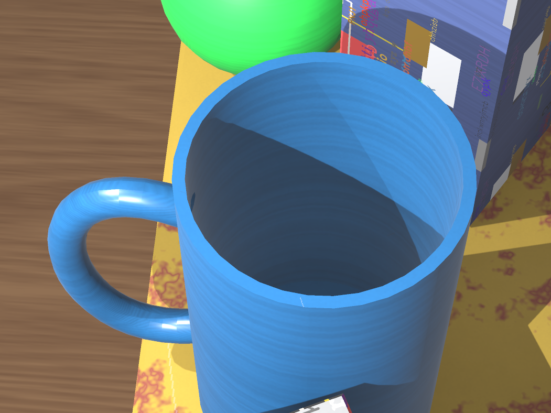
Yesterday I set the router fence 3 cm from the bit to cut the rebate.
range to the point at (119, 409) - 116 cm
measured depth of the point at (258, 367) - 34 cm
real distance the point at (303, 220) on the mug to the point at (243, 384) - 7 cm
